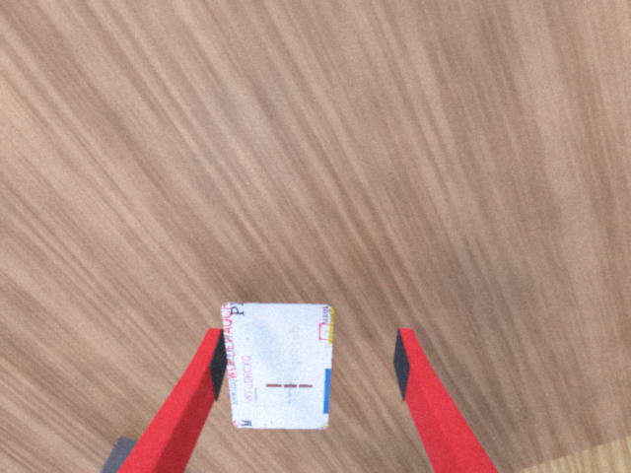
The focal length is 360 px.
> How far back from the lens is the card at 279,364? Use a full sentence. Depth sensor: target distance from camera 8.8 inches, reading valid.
The camera depth at the card at 279,364 is 8.8 inches.
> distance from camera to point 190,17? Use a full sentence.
The depth of point 190,17 is 5.8 inches.
